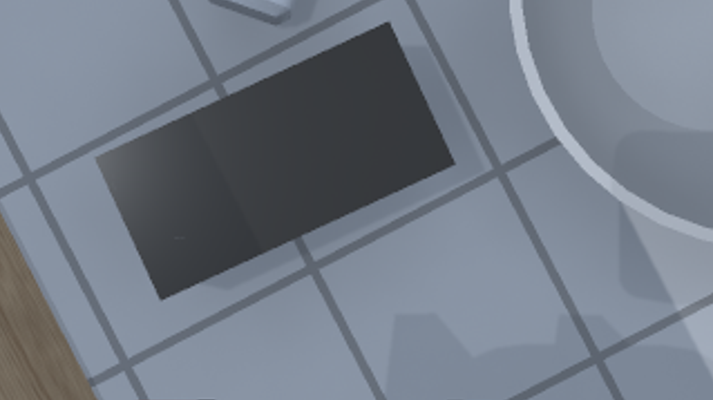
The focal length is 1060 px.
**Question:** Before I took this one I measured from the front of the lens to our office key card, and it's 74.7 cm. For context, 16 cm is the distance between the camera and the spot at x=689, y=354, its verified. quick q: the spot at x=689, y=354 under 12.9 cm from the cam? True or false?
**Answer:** false

